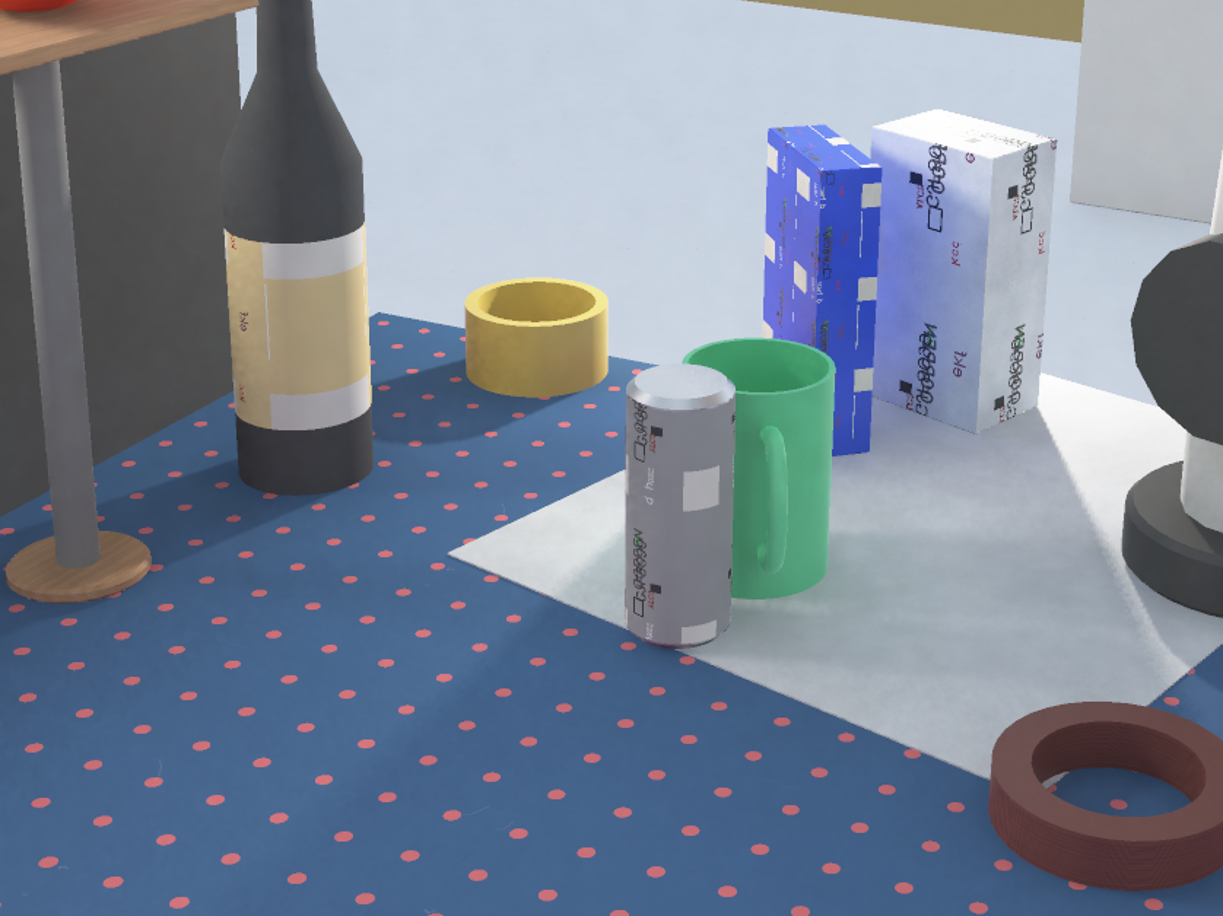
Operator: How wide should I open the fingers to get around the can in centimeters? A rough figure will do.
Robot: 5 centimeters
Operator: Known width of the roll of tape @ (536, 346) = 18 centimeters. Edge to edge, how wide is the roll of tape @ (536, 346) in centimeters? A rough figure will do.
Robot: 18 centimeters
